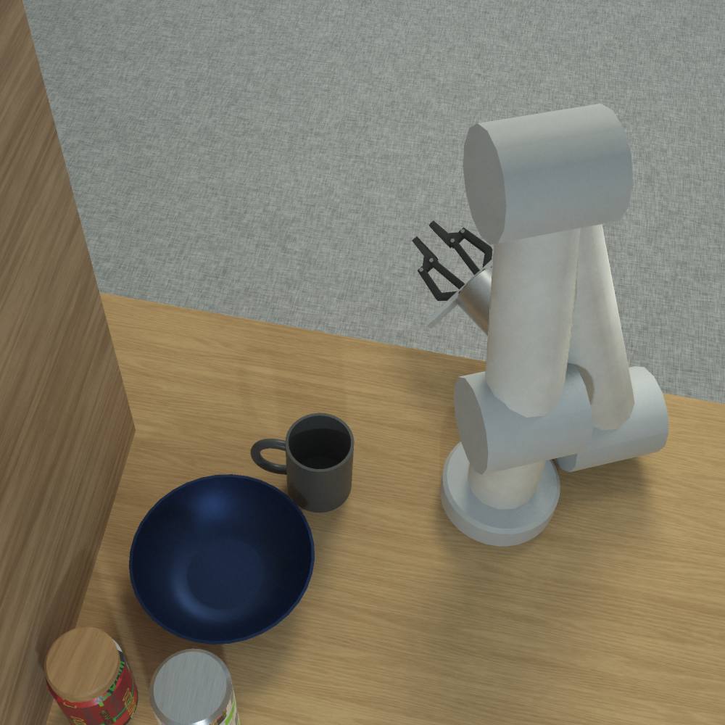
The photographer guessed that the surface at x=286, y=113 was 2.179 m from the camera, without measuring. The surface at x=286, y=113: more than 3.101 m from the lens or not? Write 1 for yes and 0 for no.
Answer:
0
